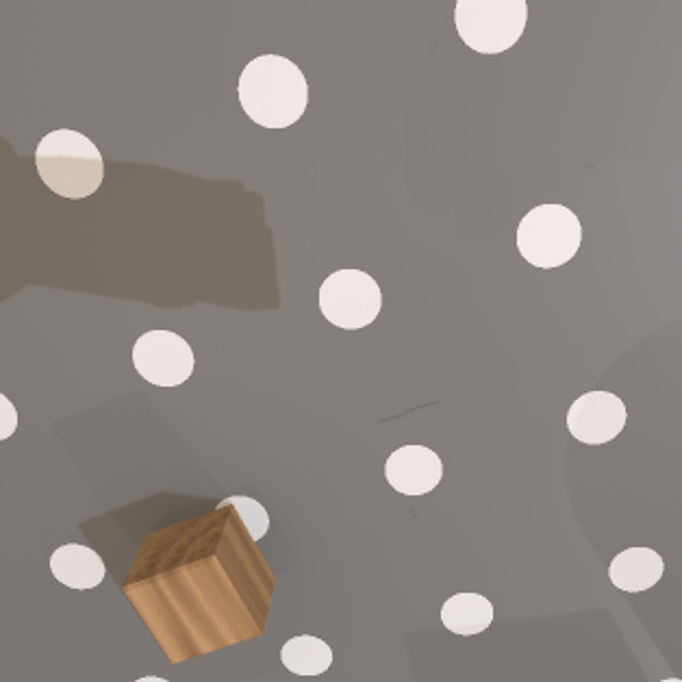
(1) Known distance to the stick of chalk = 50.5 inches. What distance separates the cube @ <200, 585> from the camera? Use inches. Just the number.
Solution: 8
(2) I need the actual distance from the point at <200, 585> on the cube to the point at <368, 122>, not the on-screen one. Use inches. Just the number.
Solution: 4.2
